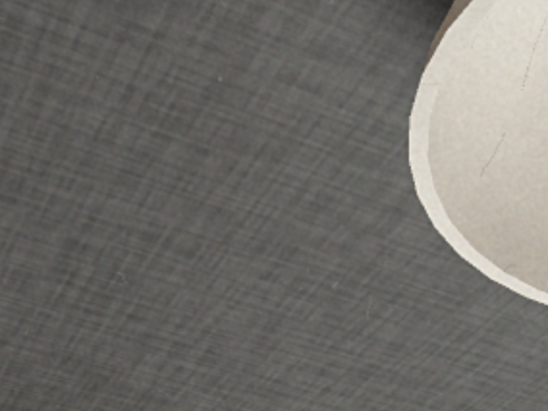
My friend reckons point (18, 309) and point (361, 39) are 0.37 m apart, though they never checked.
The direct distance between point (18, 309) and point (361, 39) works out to 0.12 m.
